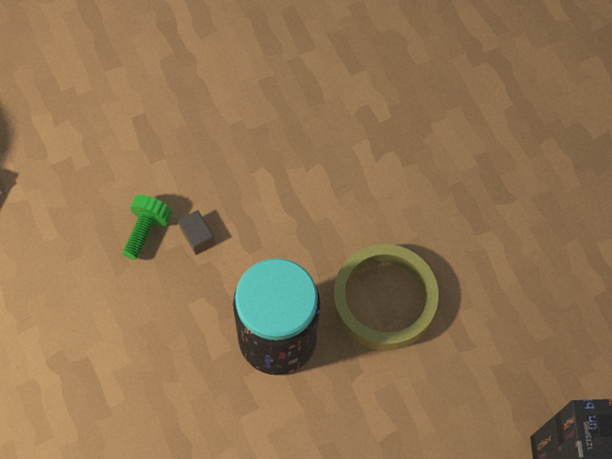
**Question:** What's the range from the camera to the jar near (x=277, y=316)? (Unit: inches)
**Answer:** 33.5in

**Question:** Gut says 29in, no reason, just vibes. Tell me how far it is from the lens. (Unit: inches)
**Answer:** 33.5in

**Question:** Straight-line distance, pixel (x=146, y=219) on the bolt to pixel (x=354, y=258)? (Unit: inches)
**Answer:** 7.9in

